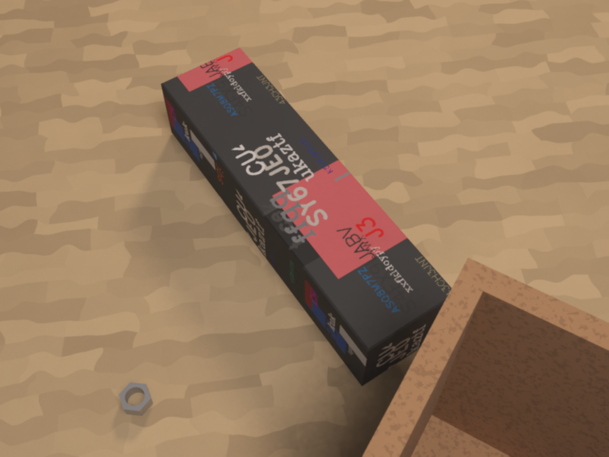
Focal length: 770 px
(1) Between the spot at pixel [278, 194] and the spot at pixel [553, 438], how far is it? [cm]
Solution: Just about 16.1 cm.
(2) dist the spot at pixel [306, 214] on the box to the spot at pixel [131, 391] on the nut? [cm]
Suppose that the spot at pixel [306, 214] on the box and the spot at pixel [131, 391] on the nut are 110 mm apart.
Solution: I get 11 cm.
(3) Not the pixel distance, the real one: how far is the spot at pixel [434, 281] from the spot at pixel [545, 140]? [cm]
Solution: Straight line: 14 cm.
